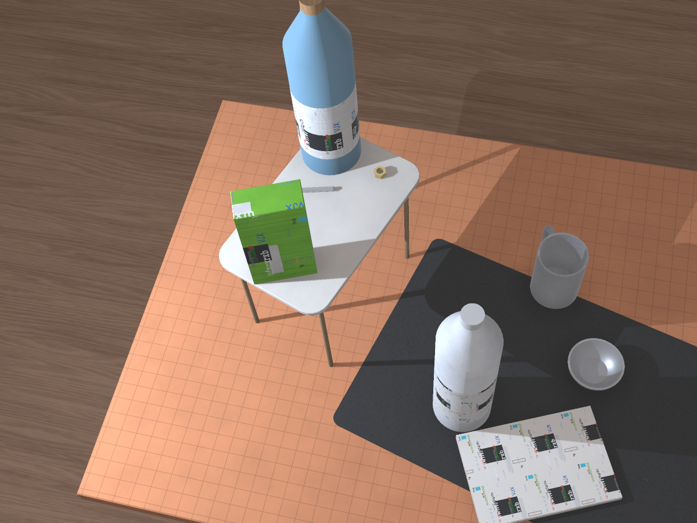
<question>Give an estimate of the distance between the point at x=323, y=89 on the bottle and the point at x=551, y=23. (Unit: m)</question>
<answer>1.846 m</answer>
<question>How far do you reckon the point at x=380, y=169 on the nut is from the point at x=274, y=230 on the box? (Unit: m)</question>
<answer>0.249 m</answer>
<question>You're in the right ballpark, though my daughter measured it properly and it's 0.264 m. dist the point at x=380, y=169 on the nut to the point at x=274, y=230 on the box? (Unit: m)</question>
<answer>0.264 m</answer>
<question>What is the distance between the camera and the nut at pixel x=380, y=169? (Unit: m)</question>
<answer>1.459 m</answer>
